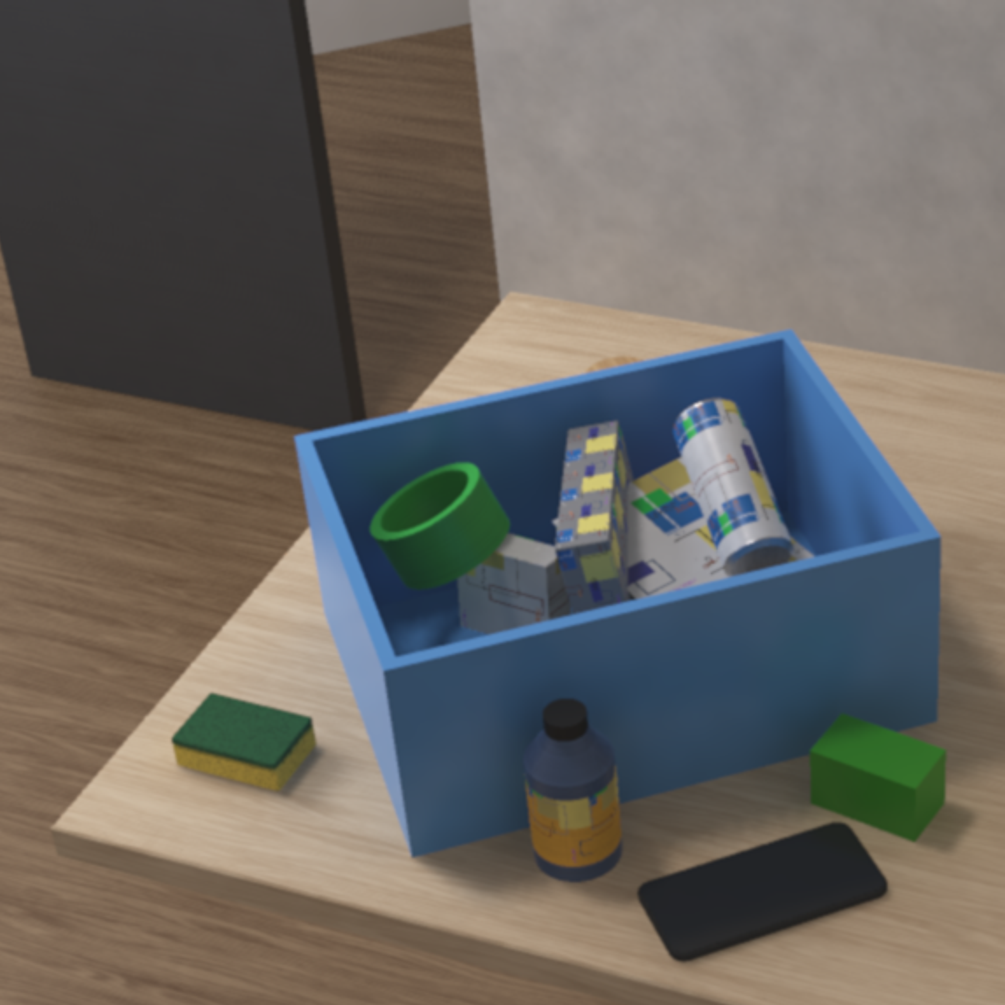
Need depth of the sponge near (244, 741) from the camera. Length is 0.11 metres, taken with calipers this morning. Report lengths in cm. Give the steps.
Physical size ≈ 11.0 cm (as stated)
Edges: (182, 726), (304, 756)
Apparent size = √((304 - 182)² + (756 - 726)²) = 126 px
Focal length ≈ 2470 px
Depth = focal length · physical size / apparent size = 2470 · 11.0 / 126 = 215.6 cm
